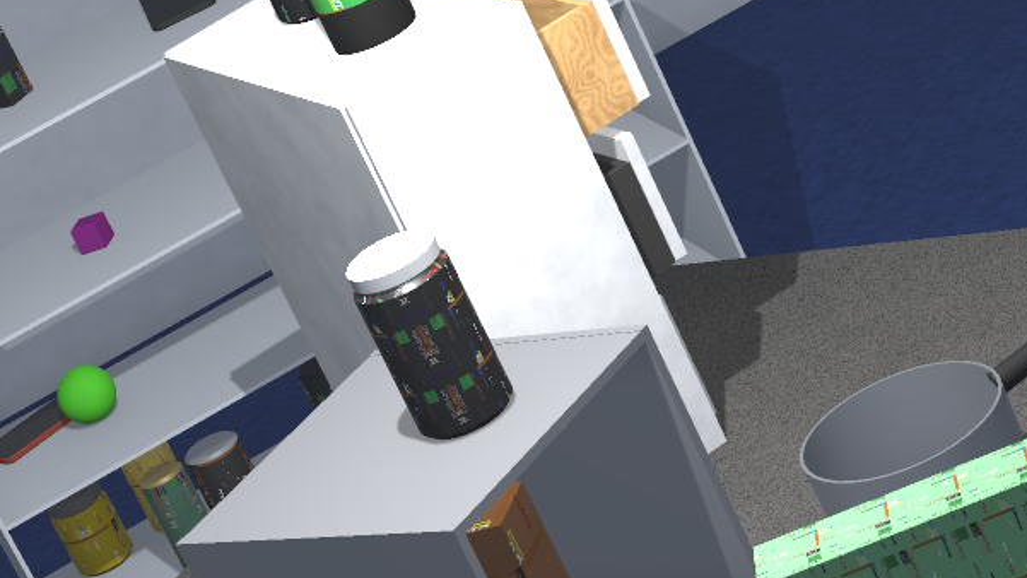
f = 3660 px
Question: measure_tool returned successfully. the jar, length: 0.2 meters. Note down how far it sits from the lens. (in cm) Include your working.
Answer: Real size ≈ 20.0 cm, as given
Endpoints: (382, 240), (476, 428)
Size in the image = √((476 − 382)² + (428 − 240)²) = 210 px
Distance from the camera = focal length × real size ÷ size in the image = 3660 × 20.0 ÷ 210 = 348.6 cm
